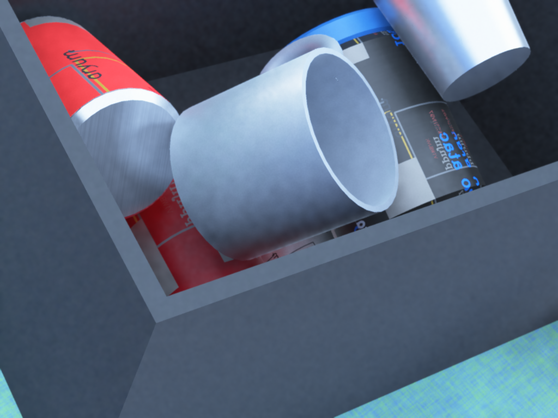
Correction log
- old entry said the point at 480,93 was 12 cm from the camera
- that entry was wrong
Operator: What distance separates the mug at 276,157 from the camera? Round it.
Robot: The camera is 55 cm from the mug at 276,157.
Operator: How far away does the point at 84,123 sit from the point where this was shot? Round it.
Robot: 56 cm, roughly.
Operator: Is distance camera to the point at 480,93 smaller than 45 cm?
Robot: nope
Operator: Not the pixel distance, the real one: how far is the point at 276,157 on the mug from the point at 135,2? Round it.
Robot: Straight line: 19 cm.
